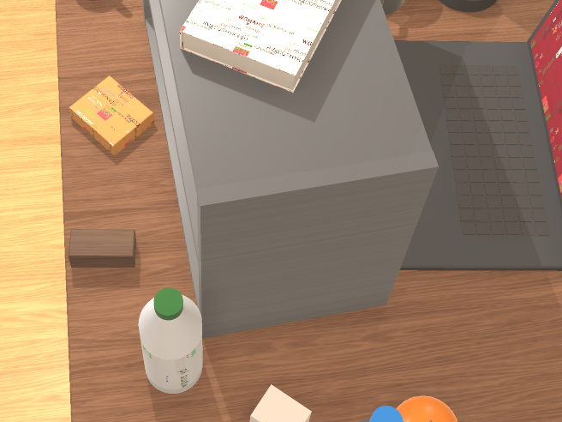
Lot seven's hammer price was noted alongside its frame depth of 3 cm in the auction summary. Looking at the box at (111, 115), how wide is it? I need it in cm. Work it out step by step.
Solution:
Distance from the camera ~ 135.1 cm
Opposite edges: (87, 93), (136, 137)
Size in pixels = sqrt((136 - 87)**2 + (137 - 93)**2) = 66 px
Focal length ~ 1010 px
Real size = distance from the camera * size in pixels / focal length = 135.1 * 66 / 1010 = 8.8 cm
